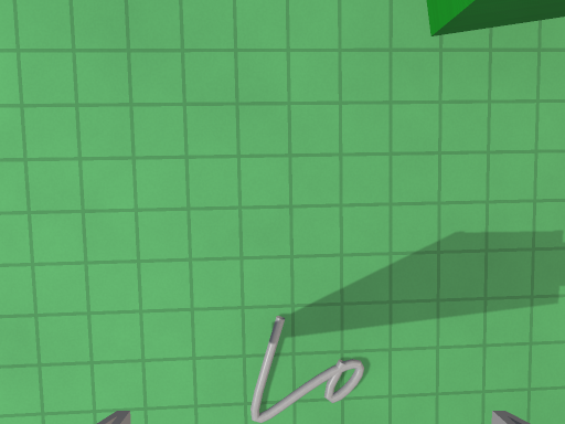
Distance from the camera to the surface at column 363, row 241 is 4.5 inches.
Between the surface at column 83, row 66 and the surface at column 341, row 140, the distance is 2.7 inches.
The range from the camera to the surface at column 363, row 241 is 4.5 inches.
